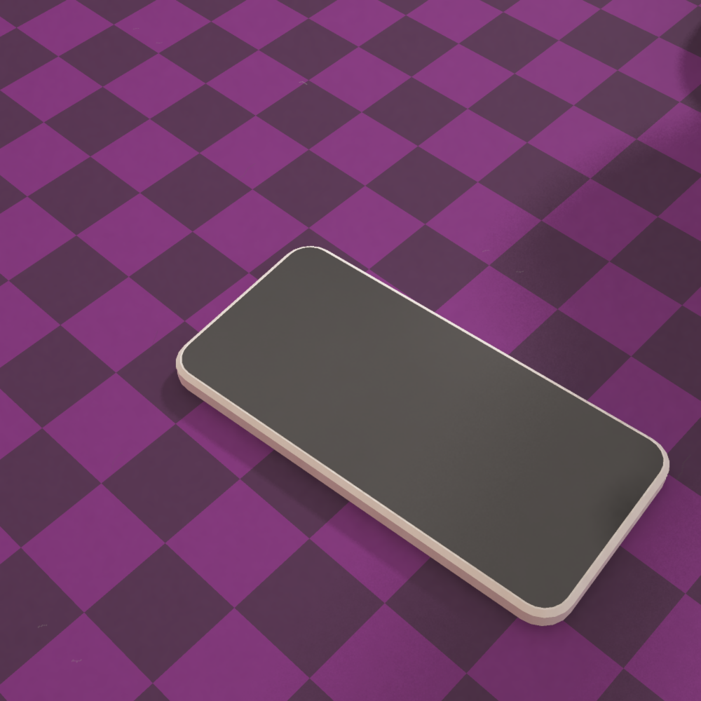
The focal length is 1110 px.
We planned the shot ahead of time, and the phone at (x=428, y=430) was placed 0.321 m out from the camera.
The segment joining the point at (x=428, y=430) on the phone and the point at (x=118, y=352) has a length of 0.103 m.
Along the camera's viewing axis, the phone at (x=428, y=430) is 0.321 m out.
